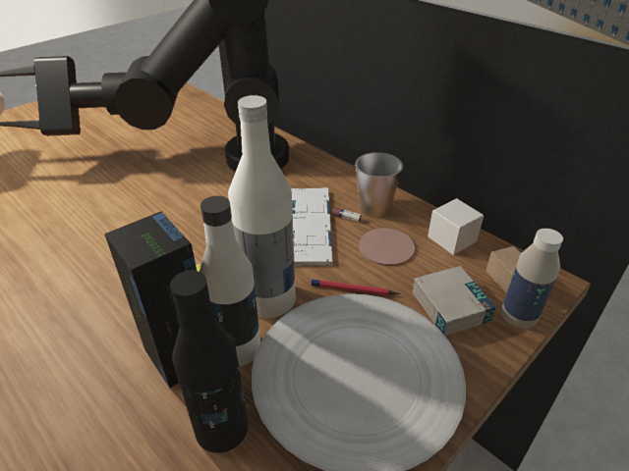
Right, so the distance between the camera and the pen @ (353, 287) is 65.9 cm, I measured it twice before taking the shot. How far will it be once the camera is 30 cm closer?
35.9 cm
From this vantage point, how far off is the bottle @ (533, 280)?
56.6 cm
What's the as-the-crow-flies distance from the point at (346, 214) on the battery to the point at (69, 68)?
50.4 cm
